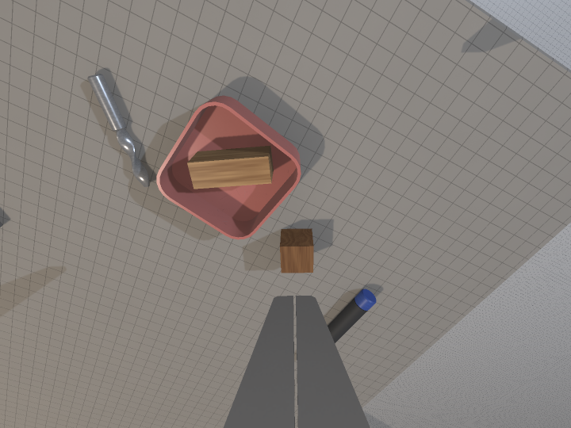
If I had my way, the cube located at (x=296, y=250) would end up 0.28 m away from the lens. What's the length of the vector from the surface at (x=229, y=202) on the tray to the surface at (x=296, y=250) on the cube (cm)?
Approximately 7.4 cm.
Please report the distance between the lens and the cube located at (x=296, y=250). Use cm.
Roughly 26.4 cm.
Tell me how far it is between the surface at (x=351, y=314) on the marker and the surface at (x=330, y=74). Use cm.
That's roughly 23.1 cm.
